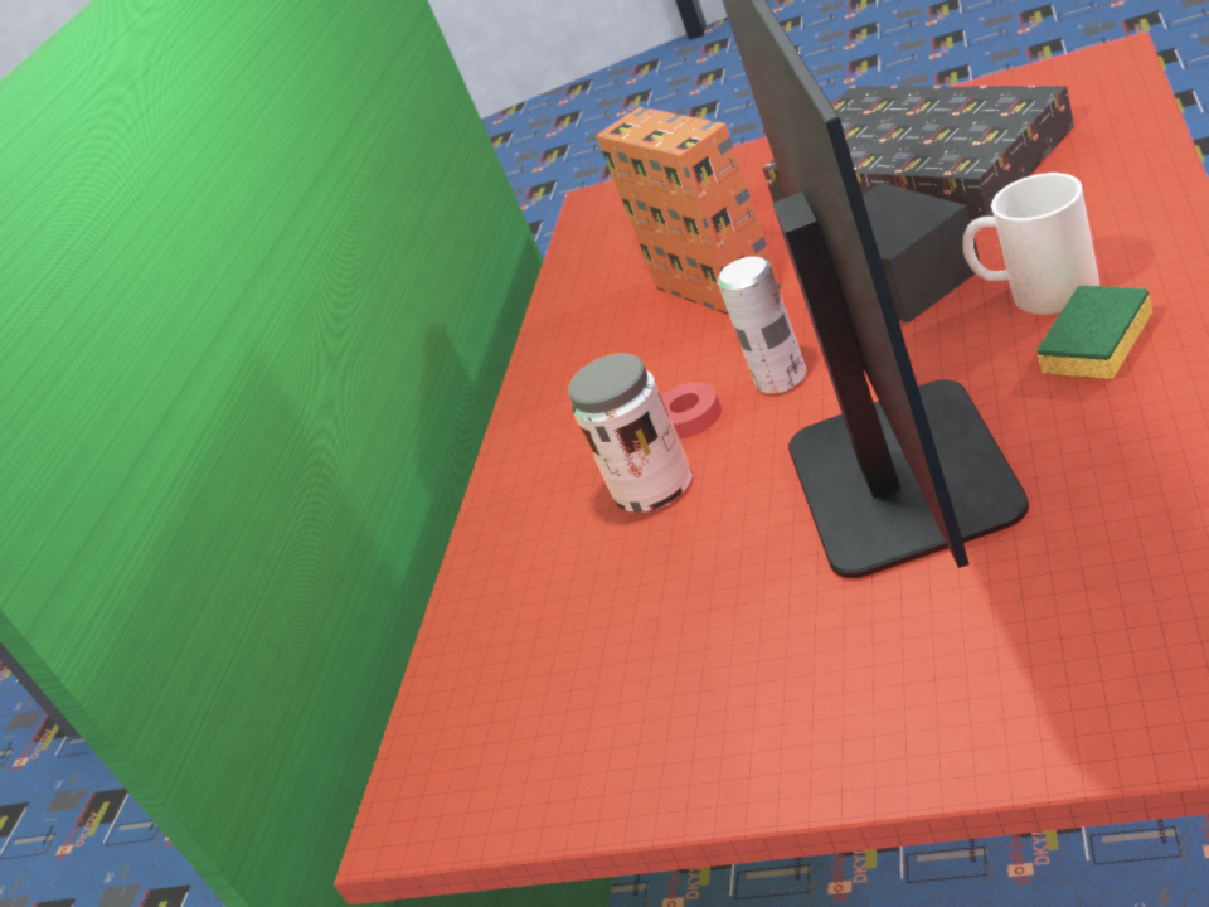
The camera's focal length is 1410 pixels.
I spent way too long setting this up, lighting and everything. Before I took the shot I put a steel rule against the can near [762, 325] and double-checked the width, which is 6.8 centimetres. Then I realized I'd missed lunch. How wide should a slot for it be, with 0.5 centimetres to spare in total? 7.3 centimetres
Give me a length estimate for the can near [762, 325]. 18.3 centimetres
